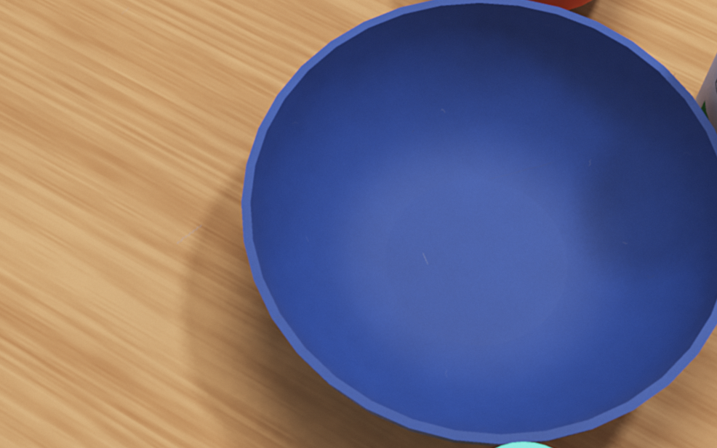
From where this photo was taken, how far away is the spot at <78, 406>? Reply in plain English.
The camera is 18.7 inches from the spot at <78, 406>.
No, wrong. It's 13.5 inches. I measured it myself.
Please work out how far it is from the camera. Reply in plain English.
It's 13.5 inches, as stated.
